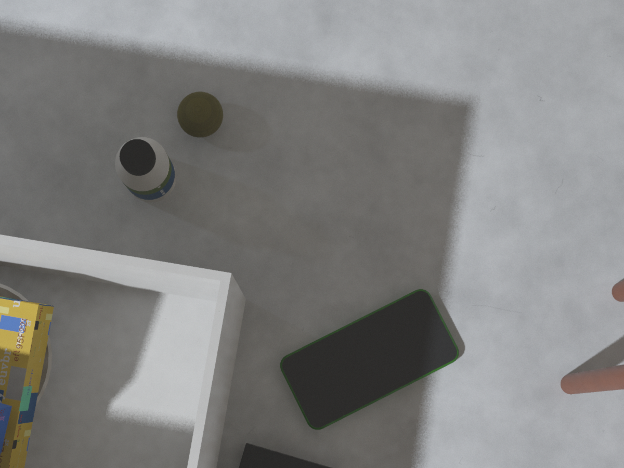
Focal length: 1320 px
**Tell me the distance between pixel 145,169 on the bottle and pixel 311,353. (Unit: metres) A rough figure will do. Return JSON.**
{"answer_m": 0.23}

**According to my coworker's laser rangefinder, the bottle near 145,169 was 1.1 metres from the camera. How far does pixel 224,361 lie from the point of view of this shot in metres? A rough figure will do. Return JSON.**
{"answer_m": 1.05}

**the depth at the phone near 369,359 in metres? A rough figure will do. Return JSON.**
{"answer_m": 1.17}

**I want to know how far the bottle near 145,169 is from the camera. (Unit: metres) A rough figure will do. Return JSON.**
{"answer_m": 1.1}

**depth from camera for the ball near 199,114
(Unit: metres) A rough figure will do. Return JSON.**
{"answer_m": 1.17}

